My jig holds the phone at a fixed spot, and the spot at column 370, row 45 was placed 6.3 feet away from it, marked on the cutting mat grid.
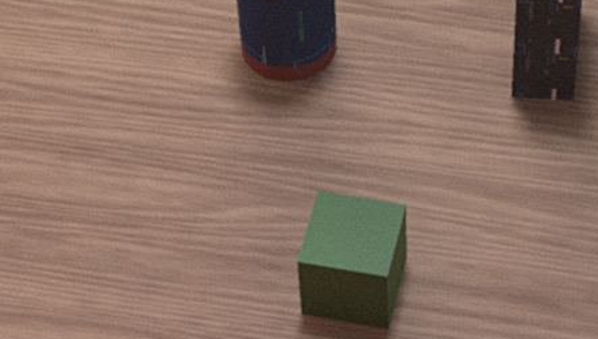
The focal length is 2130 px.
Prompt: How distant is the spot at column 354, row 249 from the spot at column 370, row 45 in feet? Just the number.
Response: 1

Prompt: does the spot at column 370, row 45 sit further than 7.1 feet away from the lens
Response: no

